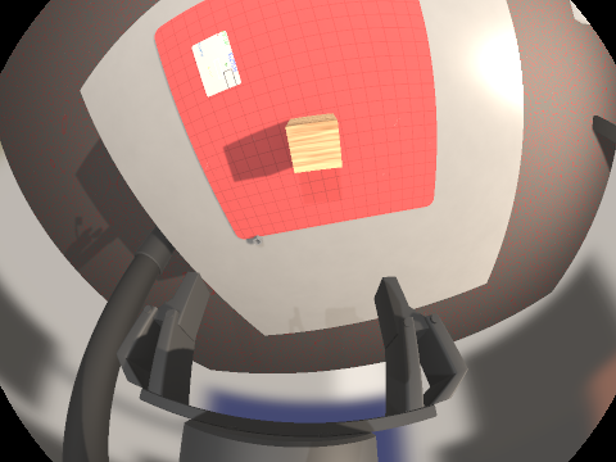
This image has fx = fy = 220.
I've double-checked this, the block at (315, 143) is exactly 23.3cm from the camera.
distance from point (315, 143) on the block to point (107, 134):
39.9cm.
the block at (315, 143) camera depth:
23.3cm.
